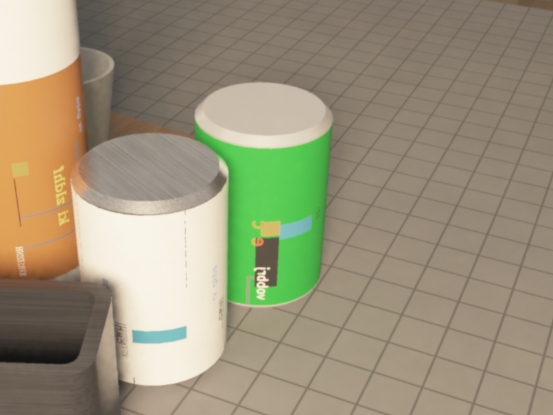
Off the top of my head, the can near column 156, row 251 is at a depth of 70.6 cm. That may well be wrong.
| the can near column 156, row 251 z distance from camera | 39.6 cm. |
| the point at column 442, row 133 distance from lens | 69.9 cm. |
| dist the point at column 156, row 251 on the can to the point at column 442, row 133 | 36.4 cm. |
